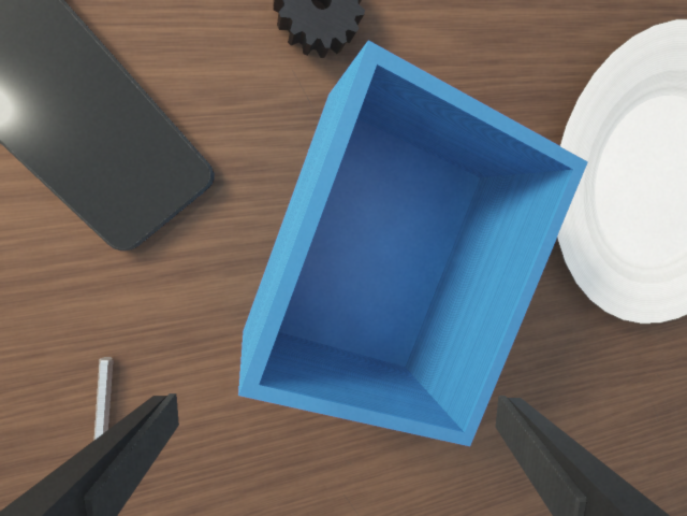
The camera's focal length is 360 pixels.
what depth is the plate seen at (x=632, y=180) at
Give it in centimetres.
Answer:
30.3
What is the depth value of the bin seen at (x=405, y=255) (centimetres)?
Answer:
26.5
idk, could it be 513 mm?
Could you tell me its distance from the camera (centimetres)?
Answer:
26.5
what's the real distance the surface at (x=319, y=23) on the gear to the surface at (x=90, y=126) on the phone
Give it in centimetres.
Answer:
14.3
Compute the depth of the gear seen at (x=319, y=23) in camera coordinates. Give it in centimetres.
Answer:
21.4
